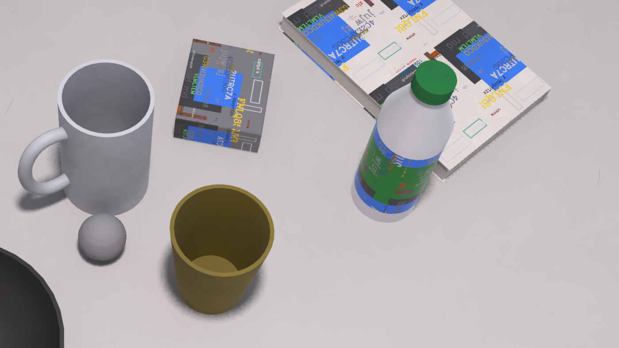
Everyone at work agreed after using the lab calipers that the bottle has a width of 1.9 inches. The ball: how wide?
~1.2 inches

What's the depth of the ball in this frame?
~26.8 inches

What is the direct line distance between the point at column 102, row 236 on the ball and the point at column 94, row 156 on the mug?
~2.3 inches

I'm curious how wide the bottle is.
1.9 inches

